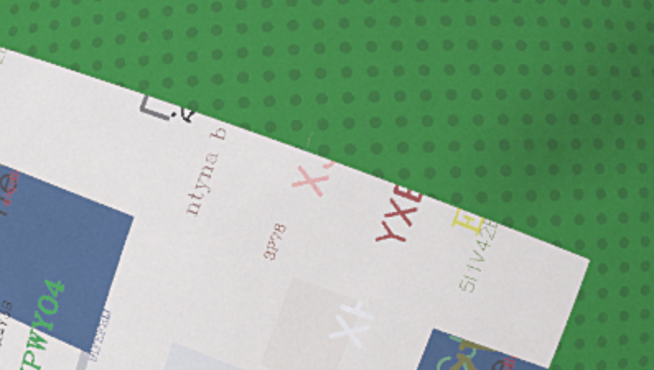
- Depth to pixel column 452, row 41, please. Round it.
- Around 0.23 m
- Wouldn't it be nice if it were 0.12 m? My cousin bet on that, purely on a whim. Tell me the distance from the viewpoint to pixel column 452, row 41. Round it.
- Around 0.23 m
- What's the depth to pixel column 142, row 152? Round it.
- Around 0.23 m
